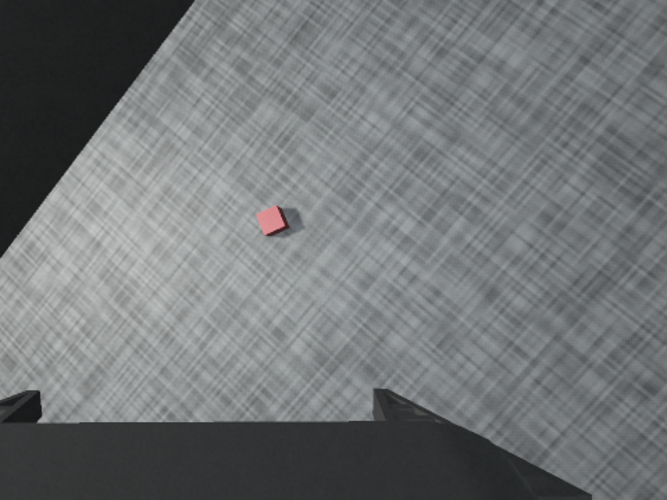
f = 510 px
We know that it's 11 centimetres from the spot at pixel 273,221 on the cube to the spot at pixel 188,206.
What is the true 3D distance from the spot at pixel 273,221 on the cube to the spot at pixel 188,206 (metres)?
0.11 m
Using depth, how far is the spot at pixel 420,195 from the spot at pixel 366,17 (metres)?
around 0.2 m
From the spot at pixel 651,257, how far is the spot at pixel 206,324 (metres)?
around 0.442 m
